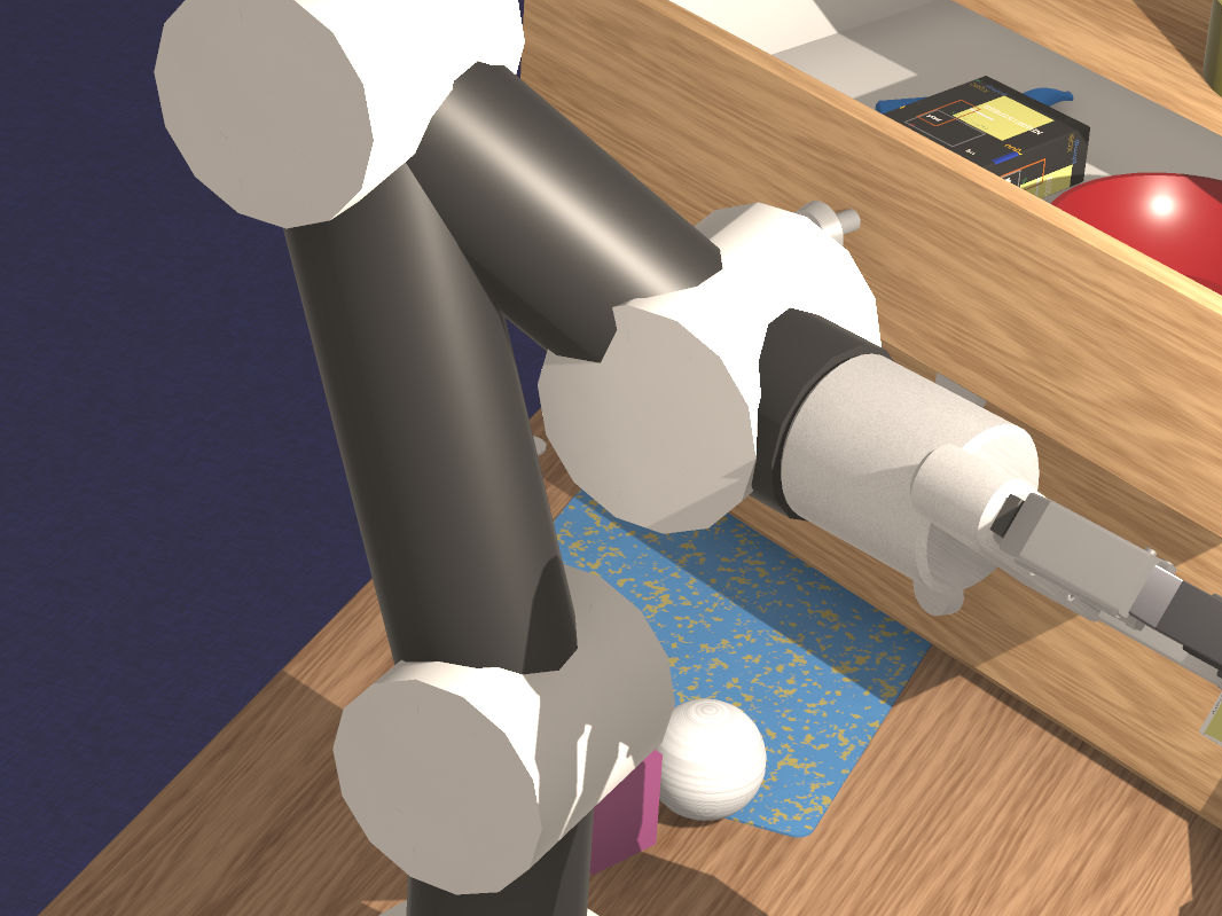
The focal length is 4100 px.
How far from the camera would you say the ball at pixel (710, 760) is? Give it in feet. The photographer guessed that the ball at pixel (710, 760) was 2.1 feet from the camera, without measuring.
6.2
